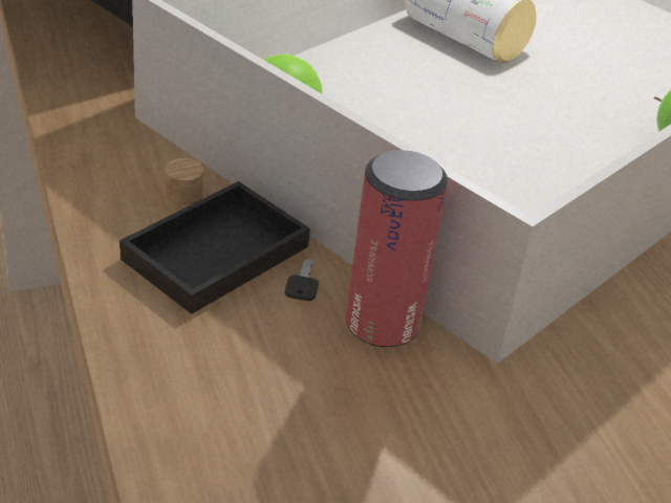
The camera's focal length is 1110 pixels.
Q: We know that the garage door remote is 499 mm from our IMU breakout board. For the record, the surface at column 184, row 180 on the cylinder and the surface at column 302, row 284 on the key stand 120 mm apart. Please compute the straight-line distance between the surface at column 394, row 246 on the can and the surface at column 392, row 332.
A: 67 mm
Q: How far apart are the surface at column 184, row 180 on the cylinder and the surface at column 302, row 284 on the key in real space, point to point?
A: I'll go with the given 120 mm.
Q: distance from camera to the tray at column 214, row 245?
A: That's 753 mm.
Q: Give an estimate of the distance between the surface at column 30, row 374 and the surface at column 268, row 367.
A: 859 mm
